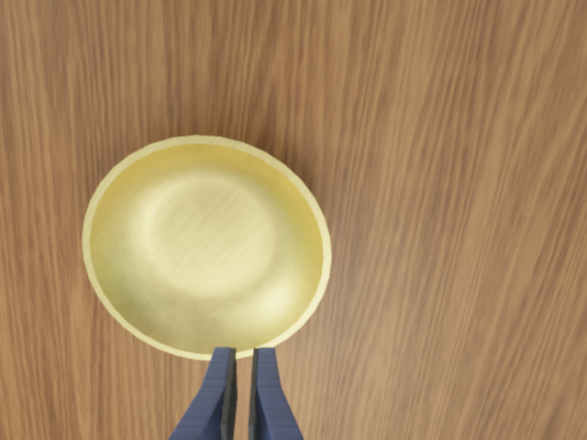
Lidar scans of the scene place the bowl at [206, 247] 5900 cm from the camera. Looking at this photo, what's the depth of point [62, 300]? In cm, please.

Close to 23 cm.

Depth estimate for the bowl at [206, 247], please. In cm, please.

It looks closer to 21.5 cm, so I'd double-check that 5900 cm.

